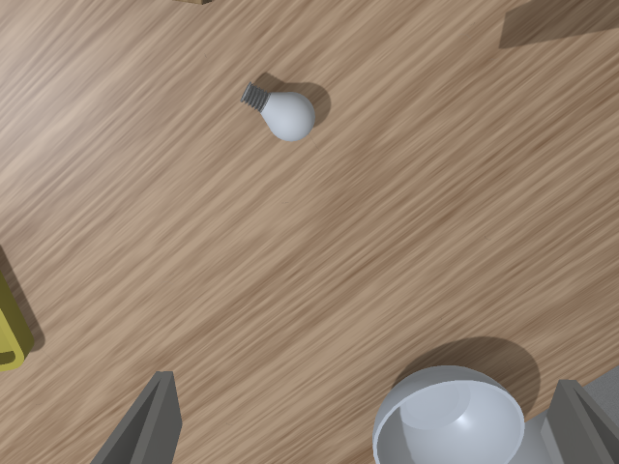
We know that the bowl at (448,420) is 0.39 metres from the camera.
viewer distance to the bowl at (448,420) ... 0.39 metres
